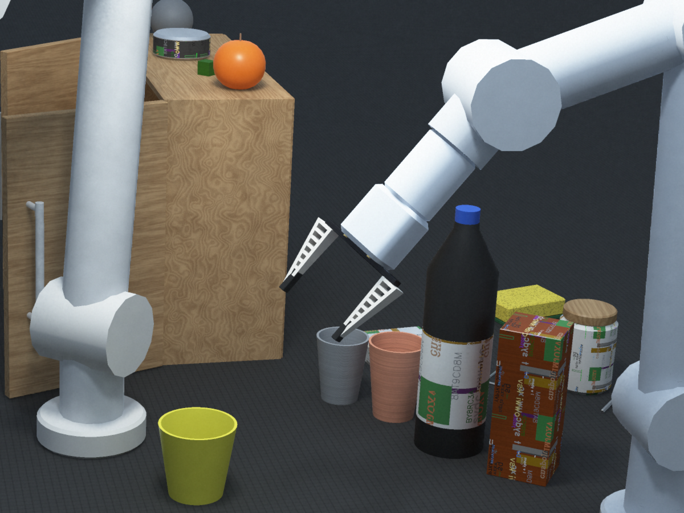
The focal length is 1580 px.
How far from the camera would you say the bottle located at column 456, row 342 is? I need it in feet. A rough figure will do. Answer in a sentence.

Measured from the camera, the bottle located at column 456, row 342 is 6 ft away.

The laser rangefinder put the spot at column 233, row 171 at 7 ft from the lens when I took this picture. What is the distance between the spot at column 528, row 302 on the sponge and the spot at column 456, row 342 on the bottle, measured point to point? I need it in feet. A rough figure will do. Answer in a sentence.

A string stretched from the spot at column 528, row 302 on the sponge to the spot at column 456, row 342 on the bottle would measure 2 ft.

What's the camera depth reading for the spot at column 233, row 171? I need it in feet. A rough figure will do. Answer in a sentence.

The depth at the spot at column 233, row 171 is 7 ft.

